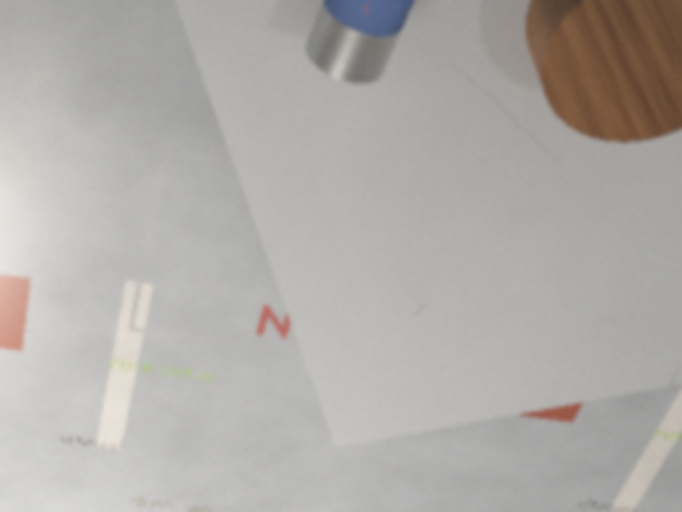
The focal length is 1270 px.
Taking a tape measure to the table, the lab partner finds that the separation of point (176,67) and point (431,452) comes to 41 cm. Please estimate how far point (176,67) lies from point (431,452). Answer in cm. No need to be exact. 41 cm
